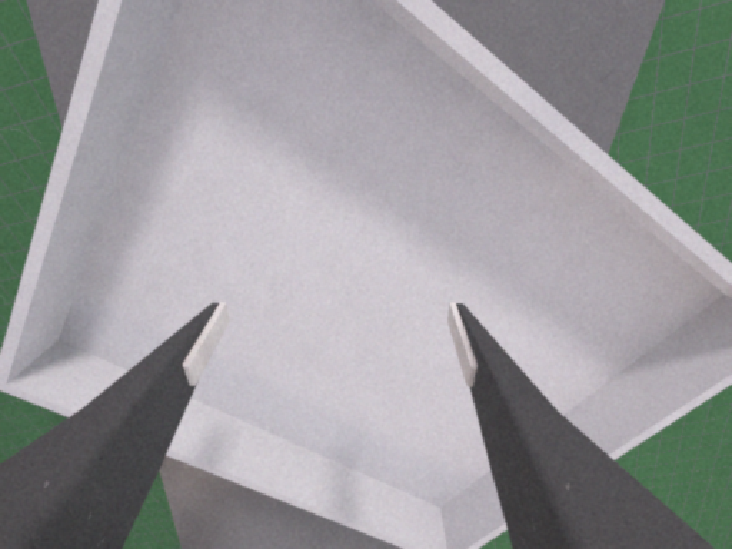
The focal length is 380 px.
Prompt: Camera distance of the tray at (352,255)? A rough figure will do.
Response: approximately 0.19 m

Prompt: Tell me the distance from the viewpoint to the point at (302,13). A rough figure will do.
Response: approximately 0.14 m

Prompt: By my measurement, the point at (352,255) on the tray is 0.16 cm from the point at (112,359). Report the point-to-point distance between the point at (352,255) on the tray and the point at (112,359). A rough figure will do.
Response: About 0.16 m, going by the photo. Is 0.16 cm a typo?

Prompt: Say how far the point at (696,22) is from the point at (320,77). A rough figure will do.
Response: approximately 0.15 m

